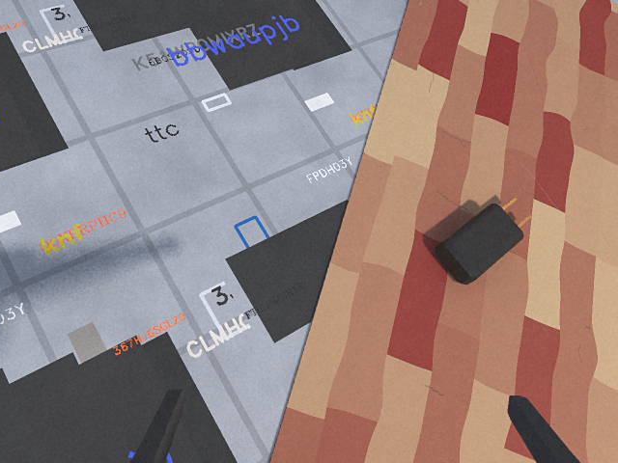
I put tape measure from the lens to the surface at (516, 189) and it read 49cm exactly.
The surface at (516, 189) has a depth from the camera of 49cm.
